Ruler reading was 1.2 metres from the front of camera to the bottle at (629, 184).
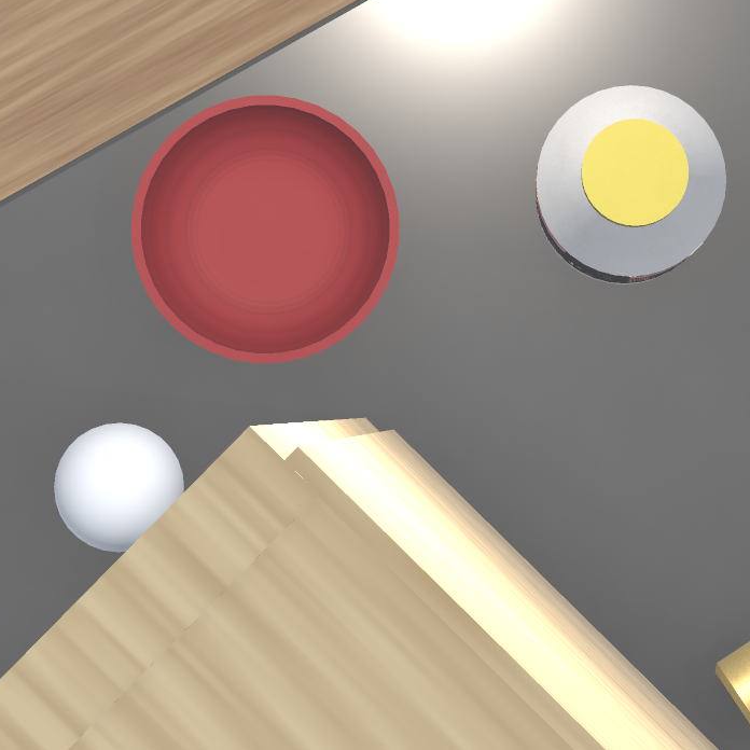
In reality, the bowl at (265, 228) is 0.07 metres wide.
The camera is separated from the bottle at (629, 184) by 1.2 metres.
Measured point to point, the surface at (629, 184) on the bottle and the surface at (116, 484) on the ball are 0.18 metres apart.
